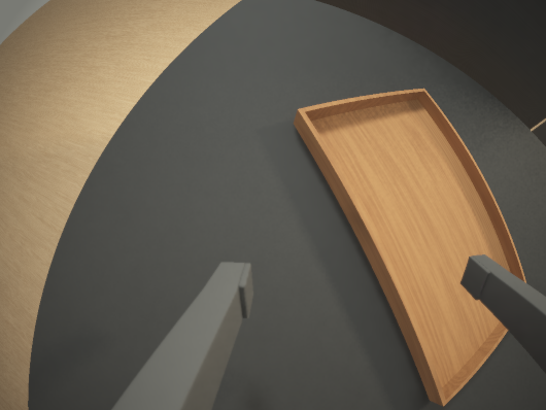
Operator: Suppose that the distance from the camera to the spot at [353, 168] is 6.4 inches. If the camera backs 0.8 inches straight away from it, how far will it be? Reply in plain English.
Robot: That comes to 7.2 inches.
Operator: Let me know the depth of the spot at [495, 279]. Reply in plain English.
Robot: 2.5 inches from the camera.
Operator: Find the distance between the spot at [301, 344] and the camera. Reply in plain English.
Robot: The camera is 4.8 inches from the spot at [301, 344].
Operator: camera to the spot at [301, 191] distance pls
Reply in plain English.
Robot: 6.1 inches.
